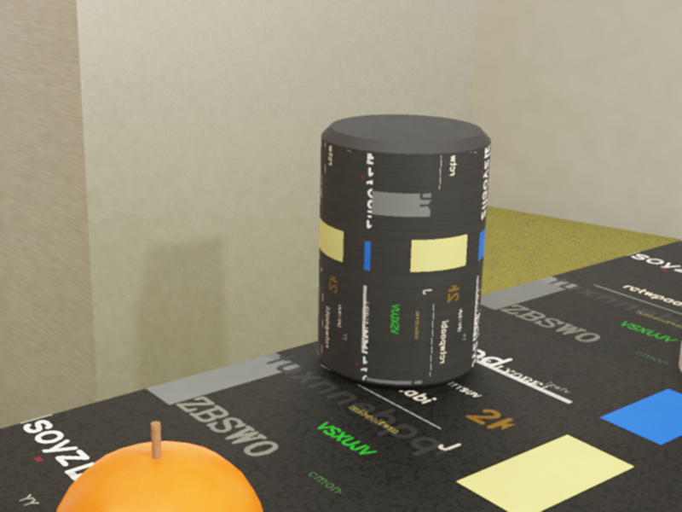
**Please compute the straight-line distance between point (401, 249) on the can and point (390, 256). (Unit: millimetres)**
6

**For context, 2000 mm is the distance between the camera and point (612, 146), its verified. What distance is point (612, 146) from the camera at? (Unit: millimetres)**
2000

